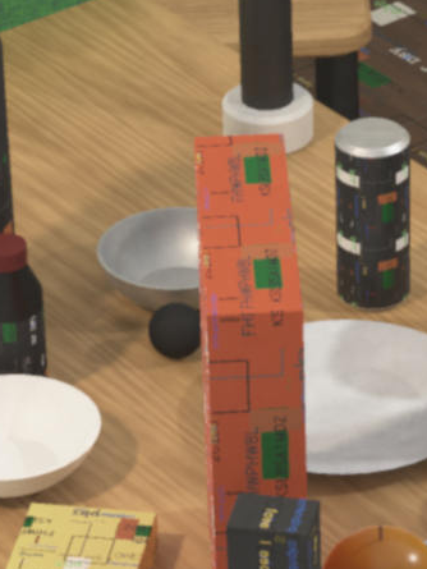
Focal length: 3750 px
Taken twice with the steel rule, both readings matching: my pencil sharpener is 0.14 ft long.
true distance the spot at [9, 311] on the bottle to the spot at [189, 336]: 0.5 ft
